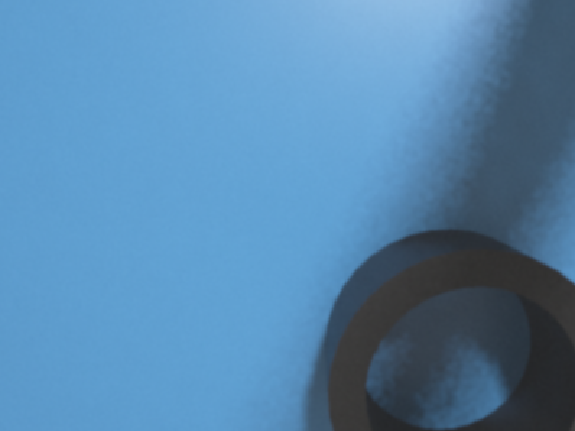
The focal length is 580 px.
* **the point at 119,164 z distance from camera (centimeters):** 24
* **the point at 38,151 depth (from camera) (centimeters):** 24
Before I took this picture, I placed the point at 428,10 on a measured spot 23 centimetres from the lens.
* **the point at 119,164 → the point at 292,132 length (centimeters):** 7
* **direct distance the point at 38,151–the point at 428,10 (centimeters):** 17
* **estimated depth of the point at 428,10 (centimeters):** 23
